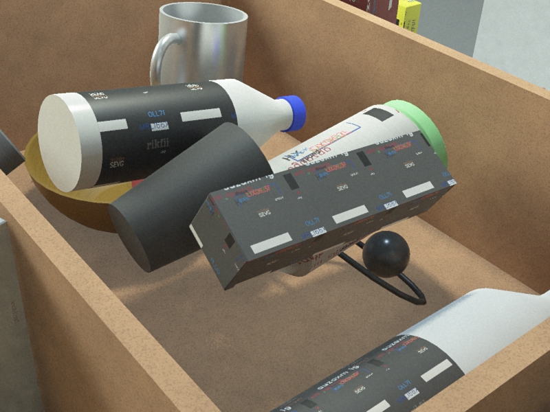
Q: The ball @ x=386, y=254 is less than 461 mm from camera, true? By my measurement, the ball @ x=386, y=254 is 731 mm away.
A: No.
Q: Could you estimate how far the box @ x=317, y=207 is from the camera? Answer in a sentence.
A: The z-distance from the camera to the box @ x=317, y=207 is 546 mm.
